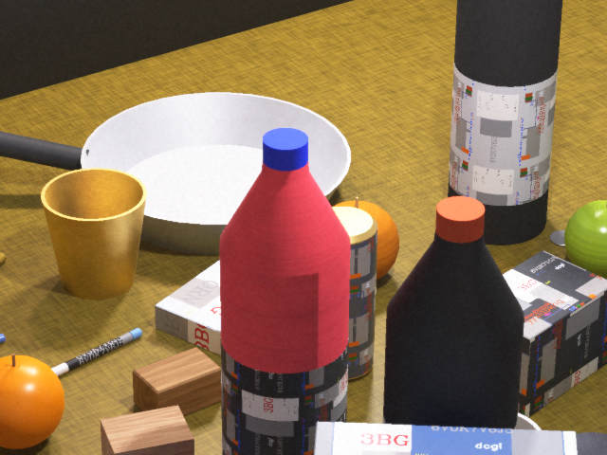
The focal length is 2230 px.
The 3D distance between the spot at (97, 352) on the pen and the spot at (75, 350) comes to 2 cm.
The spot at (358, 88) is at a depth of 219 cm.
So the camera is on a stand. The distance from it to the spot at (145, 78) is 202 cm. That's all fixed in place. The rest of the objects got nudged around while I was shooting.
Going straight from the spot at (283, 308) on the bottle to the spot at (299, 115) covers 56 cm.
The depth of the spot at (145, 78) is 202 cm.
